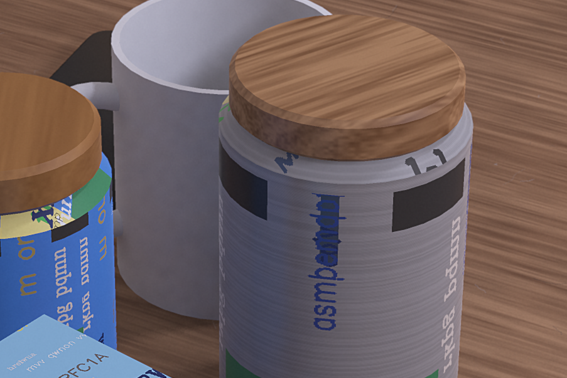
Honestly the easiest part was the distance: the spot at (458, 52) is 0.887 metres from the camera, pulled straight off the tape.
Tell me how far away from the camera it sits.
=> 0.887 metres
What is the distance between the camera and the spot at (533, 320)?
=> 0.732 metres
